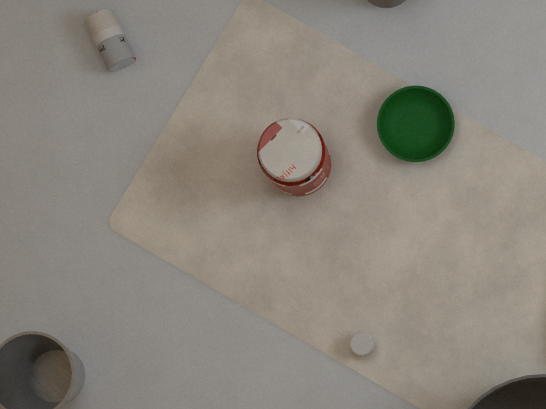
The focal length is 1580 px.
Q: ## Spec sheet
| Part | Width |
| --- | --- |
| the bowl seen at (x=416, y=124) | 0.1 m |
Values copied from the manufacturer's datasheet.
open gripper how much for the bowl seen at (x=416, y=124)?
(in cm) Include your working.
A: Real span = 10.0 cm, as given
So the width is 10.0 cm.
